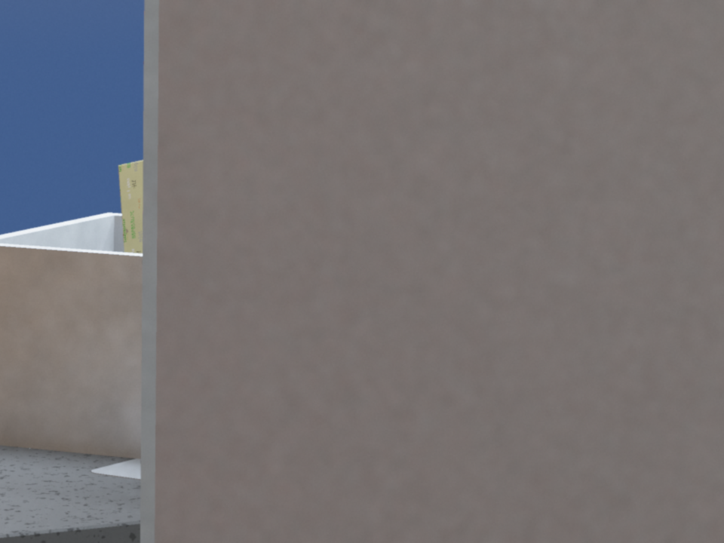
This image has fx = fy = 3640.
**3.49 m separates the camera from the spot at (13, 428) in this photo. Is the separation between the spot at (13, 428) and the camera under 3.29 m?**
no

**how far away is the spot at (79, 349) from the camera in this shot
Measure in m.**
The camera is 3.45 m from the spot at (79, 349).

